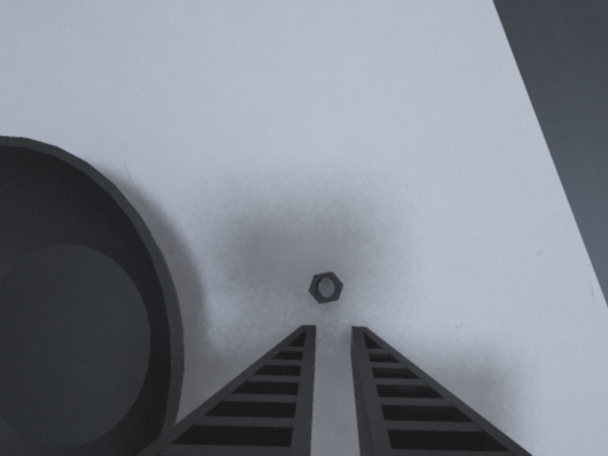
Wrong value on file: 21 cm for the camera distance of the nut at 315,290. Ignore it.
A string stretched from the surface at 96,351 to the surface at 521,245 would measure 15 cm.
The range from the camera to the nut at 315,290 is 16 cm.
